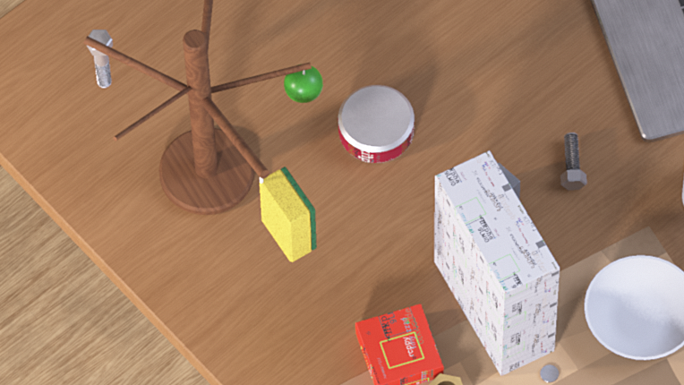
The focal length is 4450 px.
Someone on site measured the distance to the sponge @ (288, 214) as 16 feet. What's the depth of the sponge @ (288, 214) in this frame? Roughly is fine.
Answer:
16 feet
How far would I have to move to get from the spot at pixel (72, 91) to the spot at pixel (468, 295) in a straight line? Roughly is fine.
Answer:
2 feet
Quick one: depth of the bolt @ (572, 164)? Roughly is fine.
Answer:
17 feet
